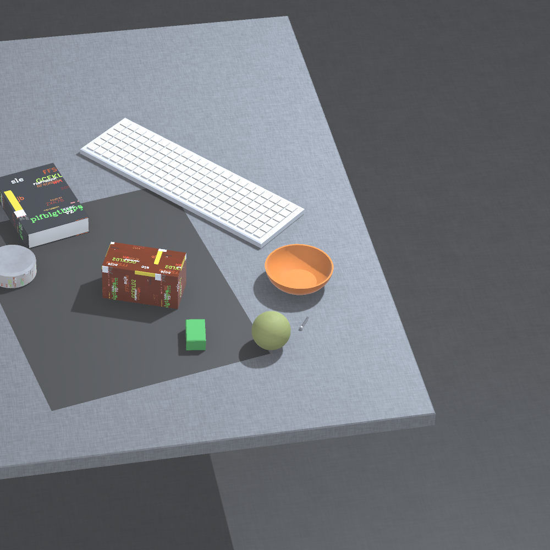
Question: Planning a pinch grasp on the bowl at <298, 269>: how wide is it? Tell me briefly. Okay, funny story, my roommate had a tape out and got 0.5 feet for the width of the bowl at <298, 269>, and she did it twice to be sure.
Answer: 0.5 feet

